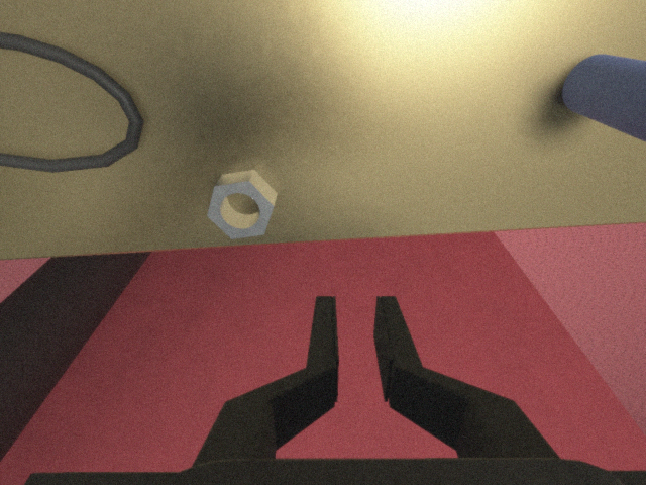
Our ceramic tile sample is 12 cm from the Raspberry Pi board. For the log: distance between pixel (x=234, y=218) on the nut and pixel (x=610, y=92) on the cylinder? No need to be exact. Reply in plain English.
15 cm

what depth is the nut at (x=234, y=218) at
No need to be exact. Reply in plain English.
I'd estimate 18 cm.

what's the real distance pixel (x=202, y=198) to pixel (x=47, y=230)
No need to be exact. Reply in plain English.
Approximately 8 cm.

